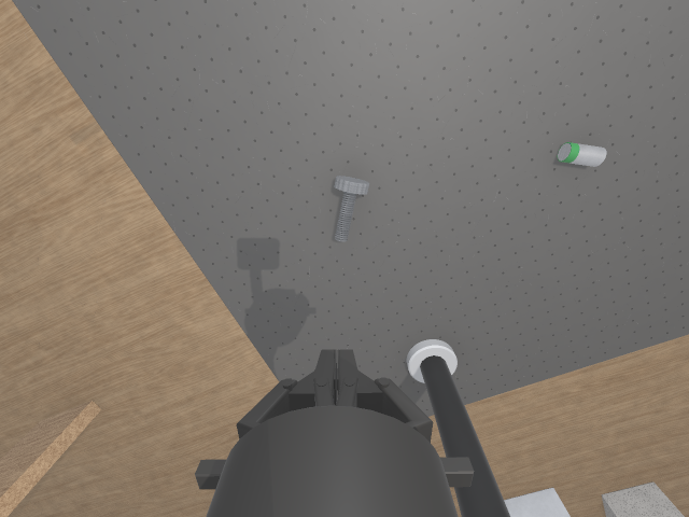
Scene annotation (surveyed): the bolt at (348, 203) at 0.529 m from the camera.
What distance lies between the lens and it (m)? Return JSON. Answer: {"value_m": 0.529}
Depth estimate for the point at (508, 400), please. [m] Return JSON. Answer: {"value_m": 1.791}
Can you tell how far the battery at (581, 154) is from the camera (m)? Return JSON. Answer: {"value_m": 0.506}
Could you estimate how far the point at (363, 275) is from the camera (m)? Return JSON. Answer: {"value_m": 0.626}
